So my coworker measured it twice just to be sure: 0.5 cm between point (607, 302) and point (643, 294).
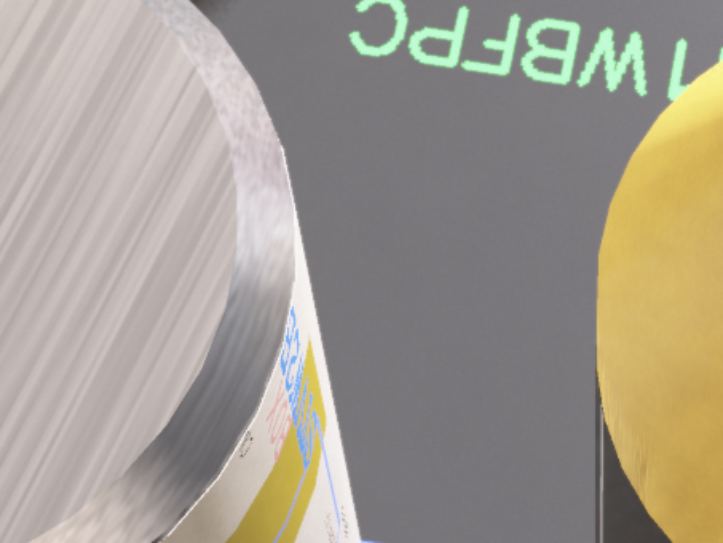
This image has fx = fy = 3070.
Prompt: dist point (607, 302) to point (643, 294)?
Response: 0.5 cm

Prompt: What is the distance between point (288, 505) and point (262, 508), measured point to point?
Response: 0.6 cm

